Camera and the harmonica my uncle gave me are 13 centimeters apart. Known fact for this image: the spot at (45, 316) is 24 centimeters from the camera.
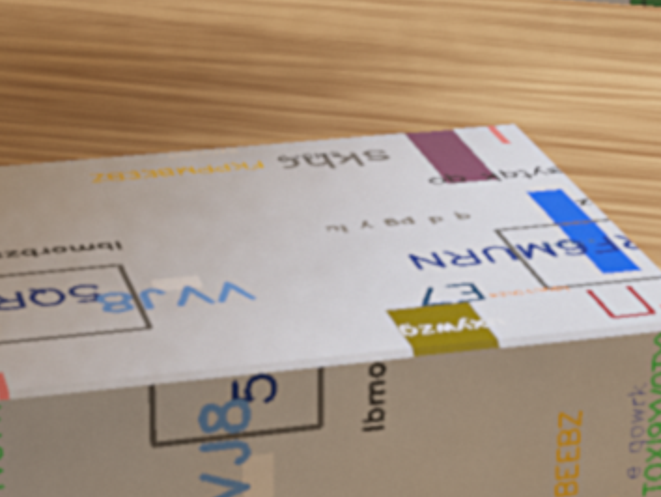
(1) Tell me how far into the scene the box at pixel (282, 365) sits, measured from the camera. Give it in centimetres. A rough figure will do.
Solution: 23 centimeters
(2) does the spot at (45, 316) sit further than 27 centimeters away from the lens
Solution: no
